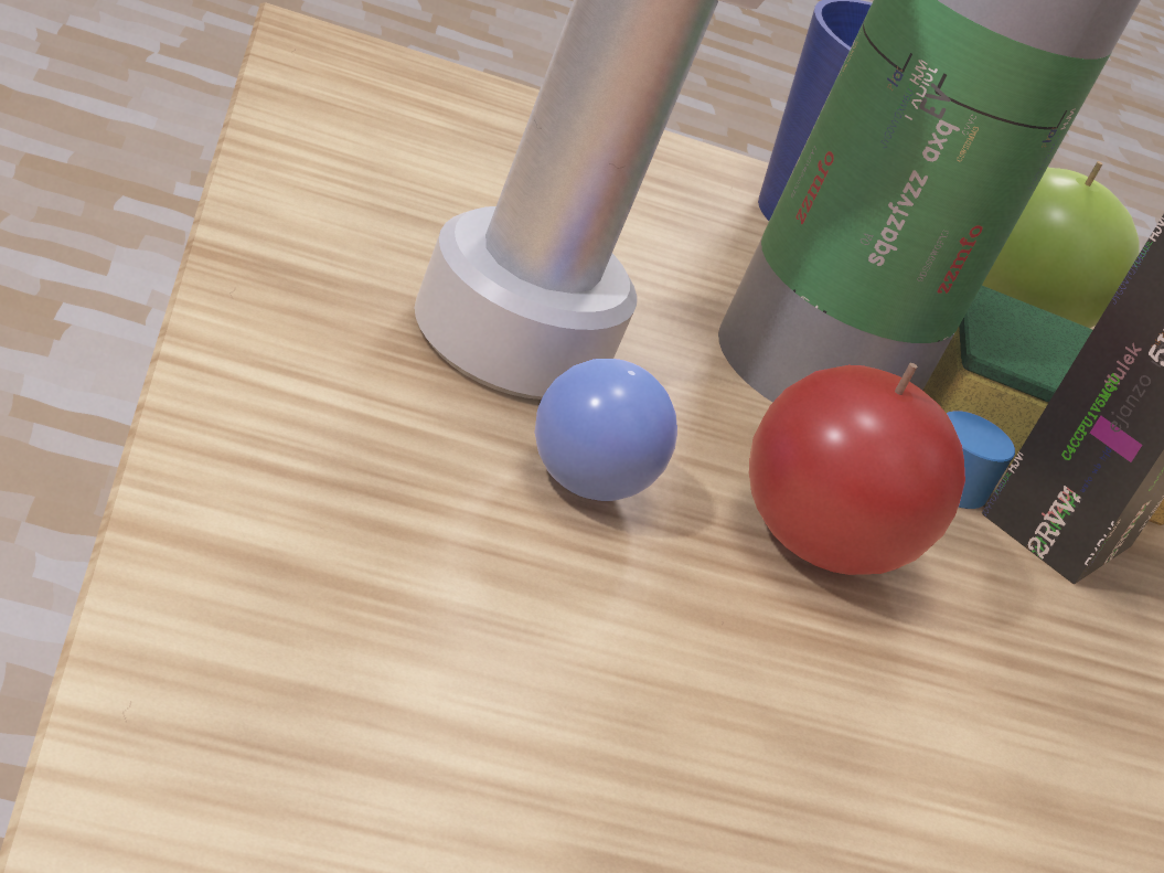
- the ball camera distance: 0.53 metres.
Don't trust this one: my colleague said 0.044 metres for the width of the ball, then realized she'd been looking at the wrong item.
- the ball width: 0.042 metres.
